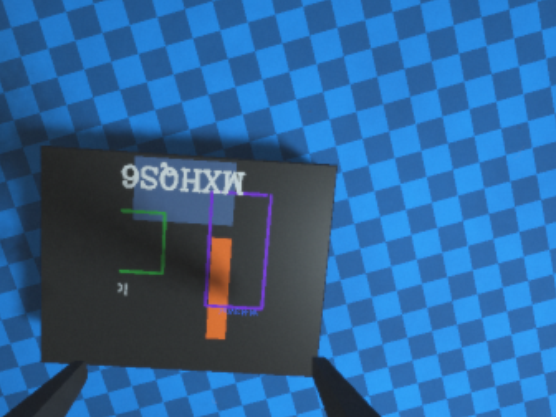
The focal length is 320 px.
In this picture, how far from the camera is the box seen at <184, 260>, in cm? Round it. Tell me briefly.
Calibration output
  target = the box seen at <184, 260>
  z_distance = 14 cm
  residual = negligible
14 cm.
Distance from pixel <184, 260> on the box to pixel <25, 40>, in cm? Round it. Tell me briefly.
It comes to 14 cm.
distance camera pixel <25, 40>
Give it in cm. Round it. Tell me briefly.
Depth: 14 cm.
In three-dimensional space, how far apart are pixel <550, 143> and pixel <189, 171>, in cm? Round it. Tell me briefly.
I get 19 cm.
